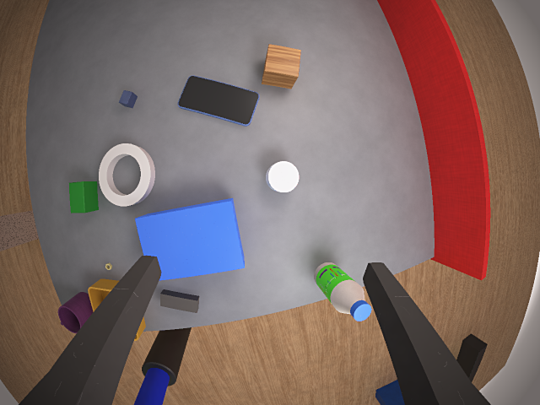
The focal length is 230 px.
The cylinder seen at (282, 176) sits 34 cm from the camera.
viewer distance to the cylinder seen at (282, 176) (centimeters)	34
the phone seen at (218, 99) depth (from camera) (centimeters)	34.5
